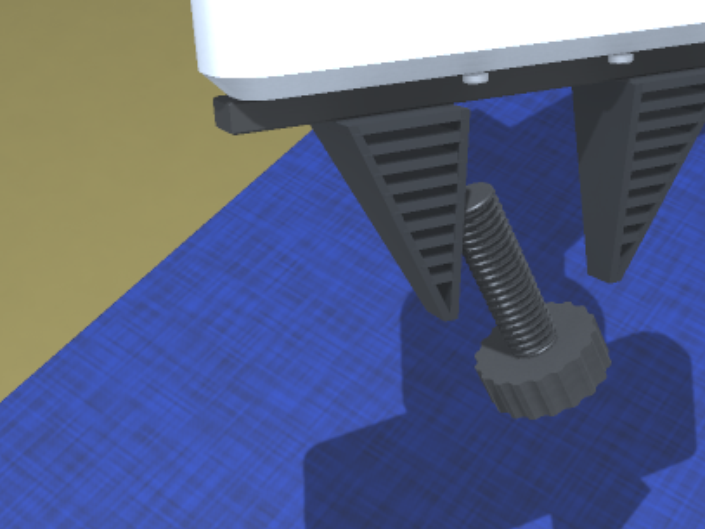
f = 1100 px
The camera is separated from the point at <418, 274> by 0.224 m.
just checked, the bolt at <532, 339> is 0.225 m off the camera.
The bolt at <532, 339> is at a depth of 0.225 m.
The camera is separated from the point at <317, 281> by 0.471 m.
